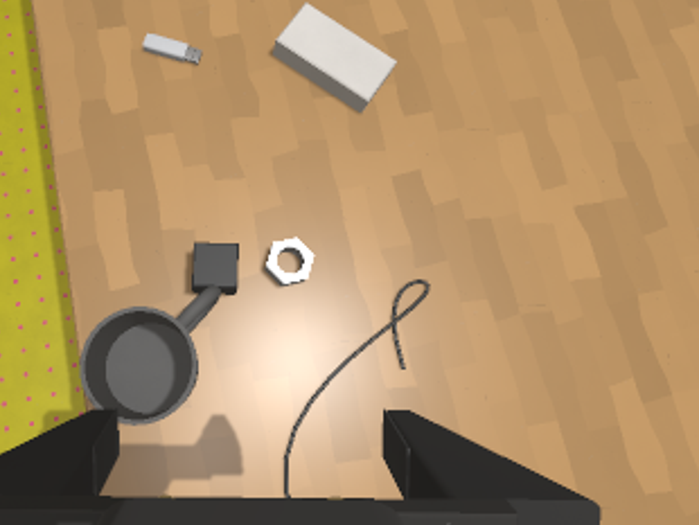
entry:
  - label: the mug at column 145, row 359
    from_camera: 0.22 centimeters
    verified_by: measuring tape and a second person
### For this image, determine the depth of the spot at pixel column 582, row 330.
48.3 centimeters.

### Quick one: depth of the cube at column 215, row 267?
38.5 centimeters.

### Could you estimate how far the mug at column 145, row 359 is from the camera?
Roughly 38.5 centimeters. The 0.22 centimeters figure must have the wrong number or unit.

